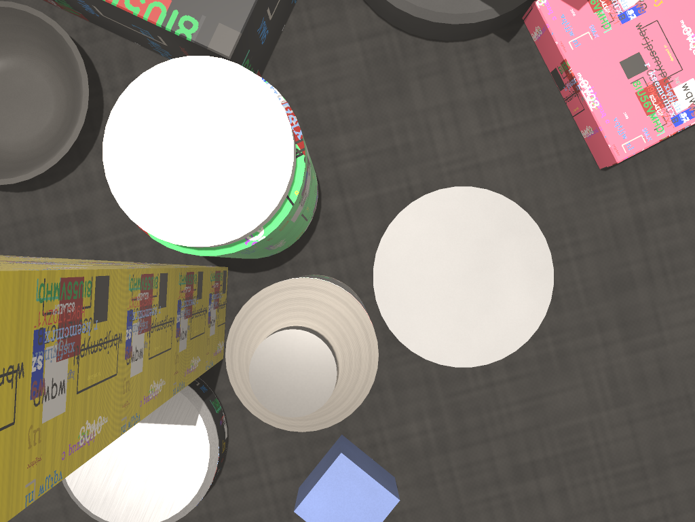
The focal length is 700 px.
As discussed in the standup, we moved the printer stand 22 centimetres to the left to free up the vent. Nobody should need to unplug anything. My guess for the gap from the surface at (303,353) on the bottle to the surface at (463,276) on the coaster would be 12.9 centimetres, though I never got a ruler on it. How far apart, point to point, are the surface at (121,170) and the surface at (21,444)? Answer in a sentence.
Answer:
I'd say 12.5 centimetres.
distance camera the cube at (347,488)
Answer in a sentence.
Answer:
I'd say 35.8 centimetres.
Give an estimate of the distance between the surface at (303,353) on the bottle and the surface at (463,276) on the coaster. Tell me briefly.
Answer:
Close to 17.6 centimetres.
